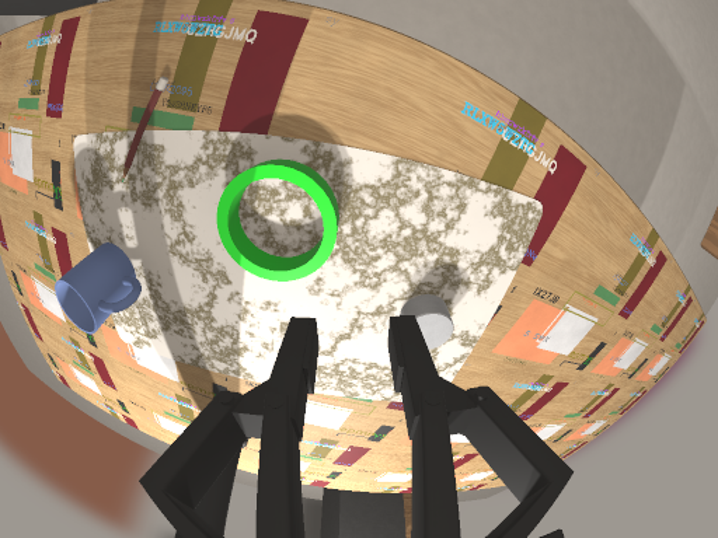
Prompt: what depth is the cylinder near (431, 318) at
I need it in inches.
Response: Close to 9.5 inches.

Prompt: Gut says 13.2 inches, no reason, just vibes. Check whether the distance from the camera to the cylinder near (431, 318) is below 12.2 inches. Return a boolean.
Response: true

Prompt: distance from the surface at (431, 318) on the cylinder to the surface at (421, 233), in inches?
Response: I get 3 inches.

